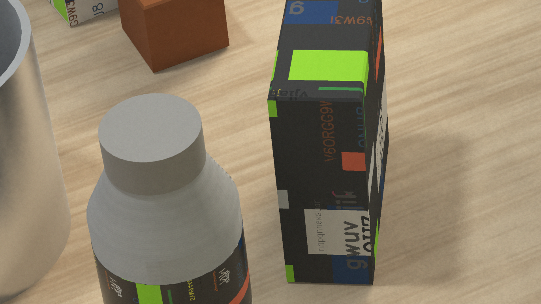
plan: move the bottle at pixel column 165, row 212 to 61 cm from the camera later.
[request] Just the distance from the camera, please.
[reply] 53.5 cm
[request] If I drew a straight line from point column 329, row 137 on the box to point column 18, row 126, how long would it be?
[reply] 10.1 cm
